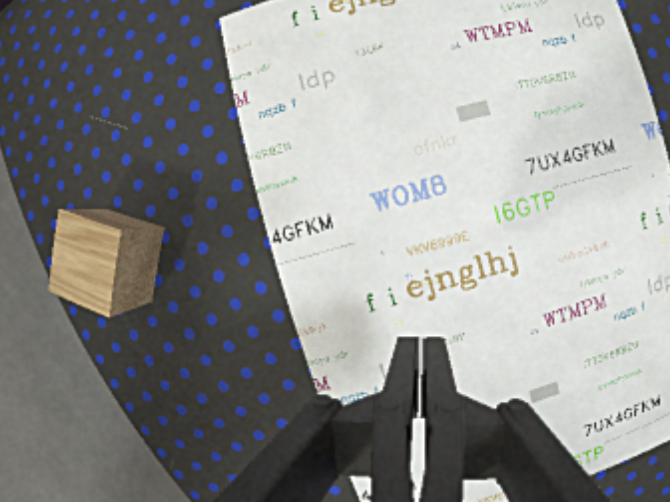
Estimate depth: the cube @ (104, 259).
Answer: 7.3 inches.
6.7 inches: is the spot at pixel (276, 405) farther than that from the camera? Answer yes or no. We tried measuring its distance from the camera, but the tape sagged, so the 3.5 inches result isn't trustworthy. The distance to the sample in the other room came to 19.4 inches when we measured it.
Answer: Yes.
